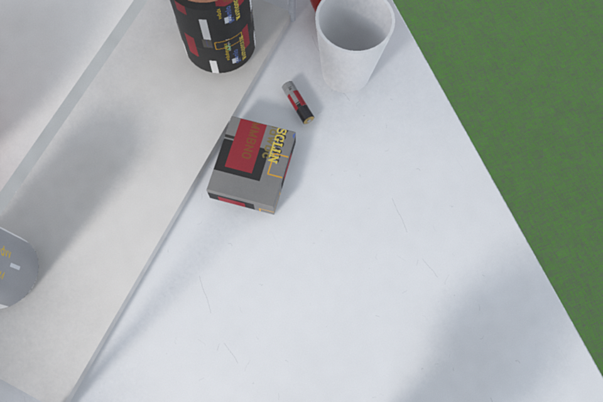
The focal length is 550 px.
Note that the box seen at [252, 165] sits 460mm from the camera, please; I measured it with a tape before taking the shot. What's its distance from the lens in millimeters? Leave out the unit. 460
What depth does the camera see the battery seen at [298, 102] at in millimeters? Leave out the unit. 491
